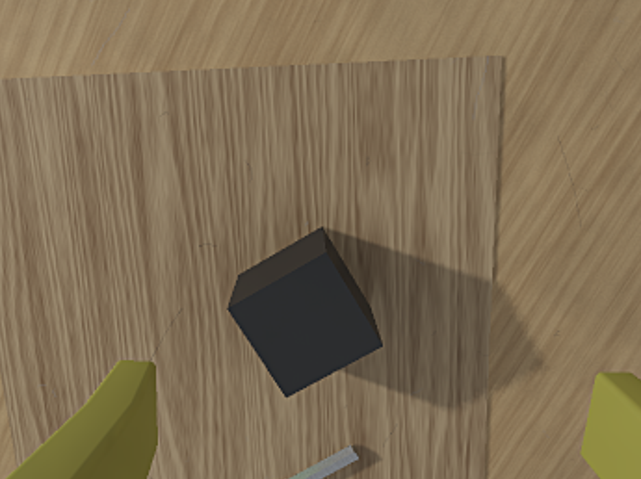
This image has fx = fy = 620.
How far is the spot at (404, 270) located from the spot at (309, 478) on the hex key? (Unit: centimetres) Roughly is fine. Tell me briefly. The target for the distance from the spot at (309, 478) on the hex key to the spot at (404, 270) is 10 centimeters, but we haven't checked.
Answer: About 12 centimeters apart.
